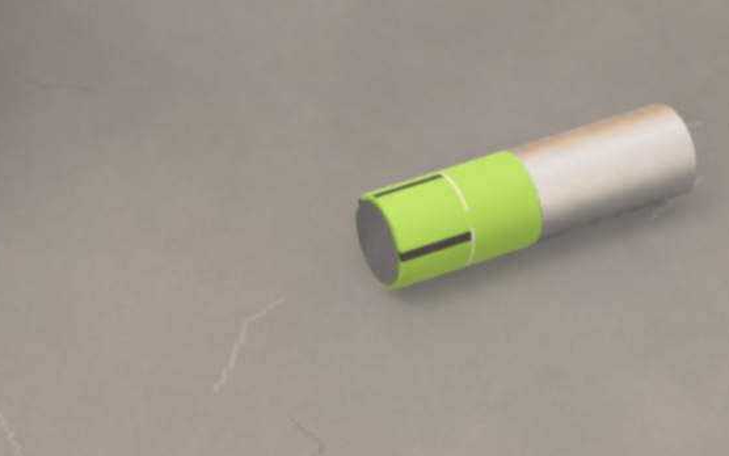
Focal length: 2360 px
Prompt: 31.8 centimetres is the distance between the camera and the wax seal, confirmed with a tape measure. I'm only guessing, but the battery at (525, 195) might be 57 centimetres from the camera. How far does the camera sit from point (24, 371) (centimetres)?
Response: About 32.6 centimetres.

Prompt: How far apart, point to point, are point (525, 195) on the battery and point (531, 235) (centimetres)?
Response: About 0.6 centimetres.

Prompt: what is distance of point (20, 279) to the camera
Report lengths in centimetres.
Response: About 33.9 centimetres.

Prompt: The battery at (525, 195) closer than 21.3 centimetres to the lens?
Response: No.

